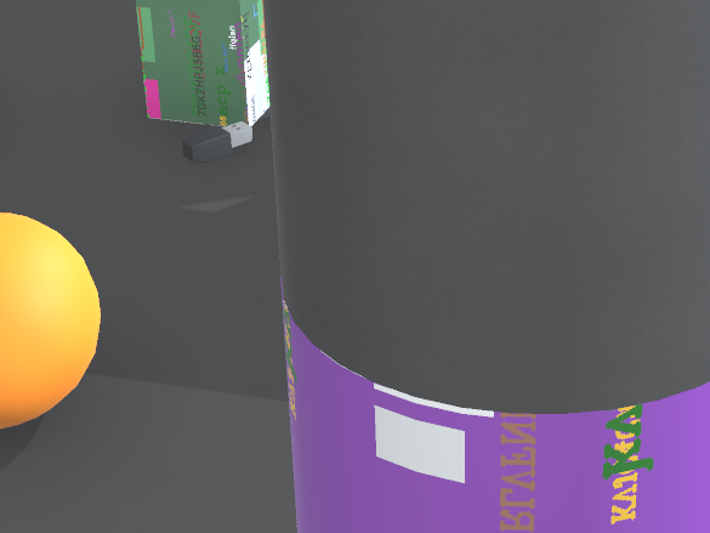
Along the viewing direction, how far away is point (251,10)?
26.8 inches.

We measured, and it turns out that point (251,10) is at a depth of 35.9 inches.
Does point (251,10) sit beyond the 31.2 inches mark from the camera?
Yes.

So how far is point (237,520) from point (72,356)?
3.9 inches.

